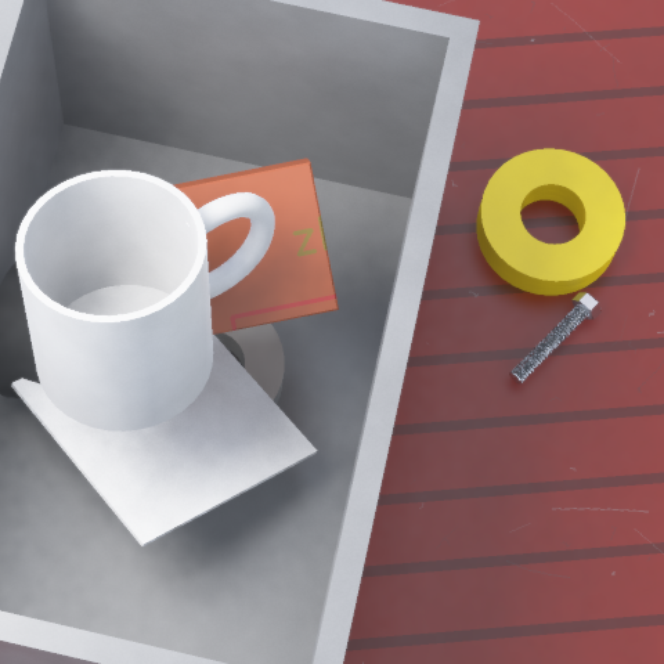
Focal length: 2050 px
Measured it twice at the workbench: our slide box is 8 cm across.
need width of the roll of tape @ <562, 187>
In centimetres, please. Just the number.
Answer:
7
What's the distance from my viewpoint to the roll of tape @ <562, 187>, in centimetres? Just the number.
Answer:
100
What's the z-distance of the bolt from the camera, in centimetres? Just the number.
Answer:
99
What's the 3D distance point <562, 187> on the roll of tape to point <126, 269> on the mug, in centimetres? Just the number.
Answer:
25
